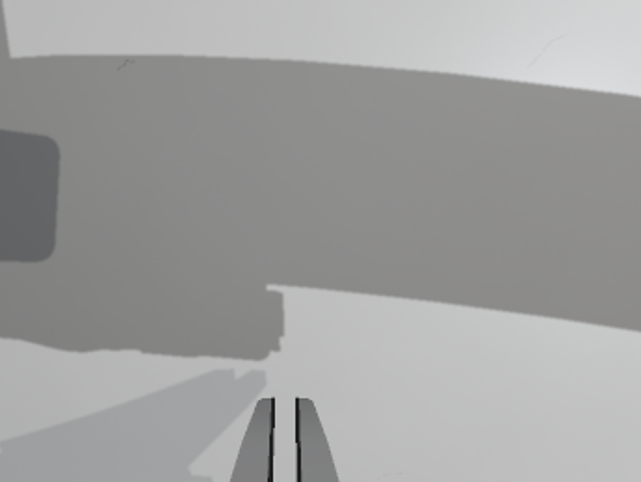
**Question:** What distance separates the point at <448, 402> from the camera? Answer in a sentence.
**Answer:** The z-distance from the camera to the point at <448, 402> is 138 mm.

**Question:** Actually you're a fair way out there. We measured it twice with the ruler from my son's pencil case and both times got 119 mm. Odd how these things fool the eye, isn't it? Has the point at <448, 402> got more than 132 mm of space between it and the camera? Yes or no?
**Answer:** No

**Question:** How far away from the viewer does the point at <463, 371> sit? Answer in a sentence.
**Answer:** Along the camera's viewing axis, the point at <463, 371> is 114 mm out.

